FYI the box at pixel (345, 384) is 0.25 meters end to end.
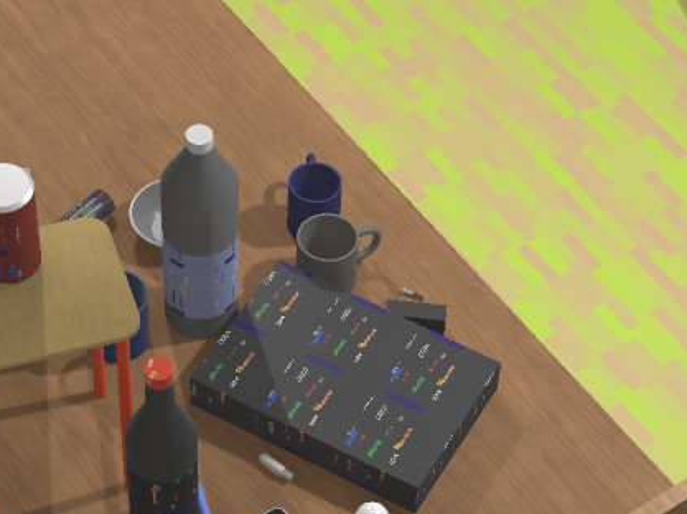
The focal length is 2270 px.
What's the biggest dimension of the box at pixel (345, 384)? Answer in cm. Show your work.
Actual span = 25.0 cm, as given
No estimate is needed, so the answer is 25.0 cm.
